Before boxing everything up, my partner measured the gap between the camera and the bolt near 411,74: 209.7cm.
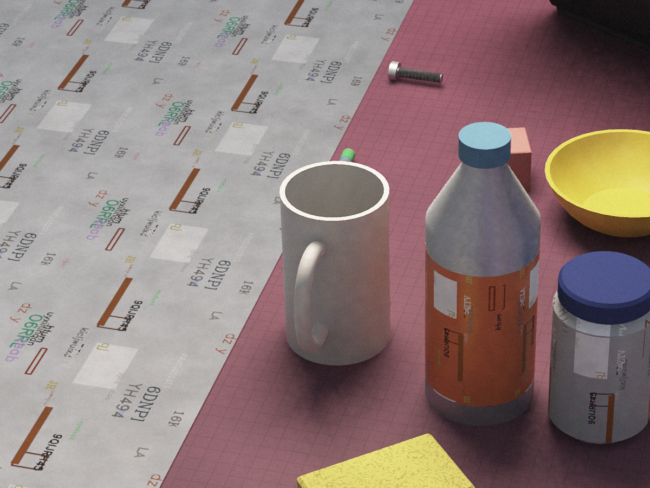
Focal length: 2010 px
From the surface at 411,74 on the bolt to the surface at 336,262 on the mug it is 49.2cm.
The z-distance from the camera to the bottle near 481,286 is 156.1cm.
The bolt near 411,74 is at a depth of 209.7cm.
